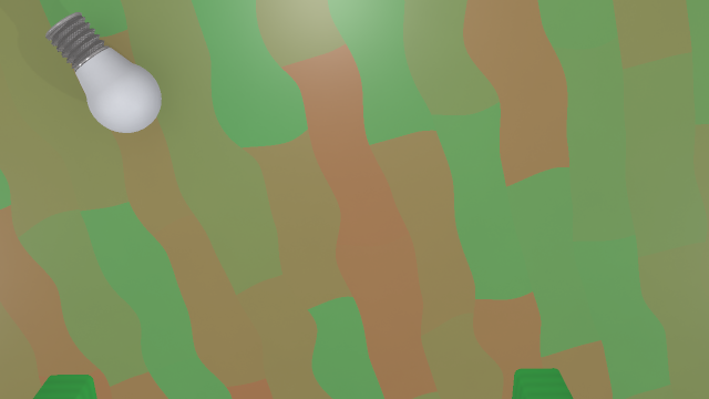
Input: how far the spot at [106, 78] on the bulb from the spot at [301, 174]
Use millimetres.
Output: 89
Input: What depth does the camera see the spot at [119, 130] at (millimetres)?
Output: 243
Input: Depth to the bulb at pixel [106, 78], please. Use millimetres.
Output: 234
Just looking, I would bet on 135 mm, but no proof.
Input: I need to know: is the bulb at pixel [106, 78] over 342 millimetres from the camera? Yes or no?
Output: No
